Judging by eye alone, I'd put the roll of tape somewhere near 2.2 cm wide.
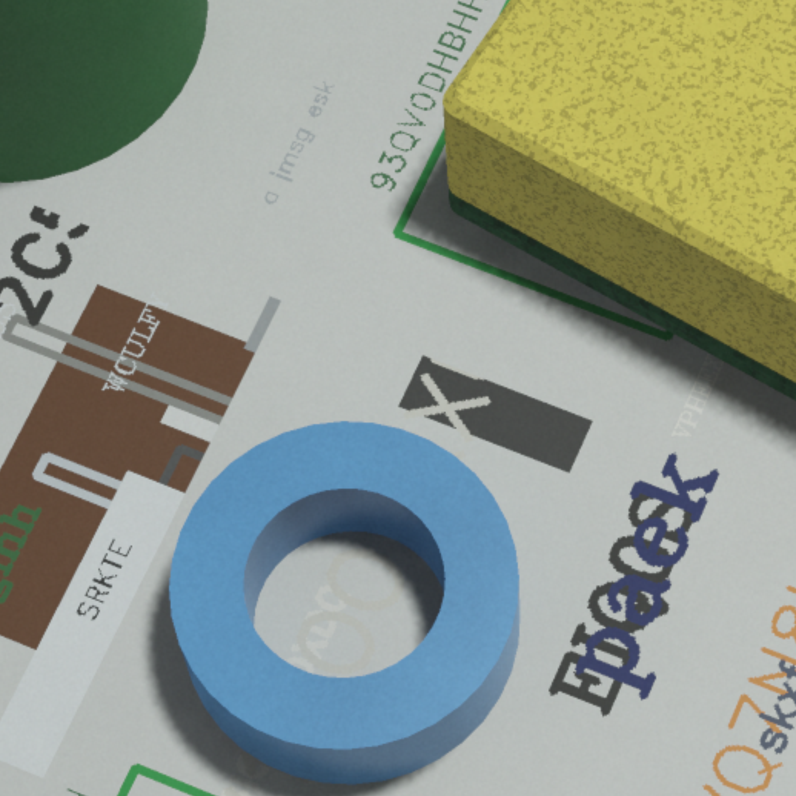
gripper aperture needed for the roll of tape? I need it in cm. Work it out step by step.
Distance ≈ 49.1 cm
Edge pixels: (171, 609), (518, 596)
Span in the image = √((518 − 171)² + (609 − 596)²) = 347 px
Focal length ≈ 3110 px
Real span = distance × span in the image / focal length = 49.1 × 347 / 3110 = 5.5 cm
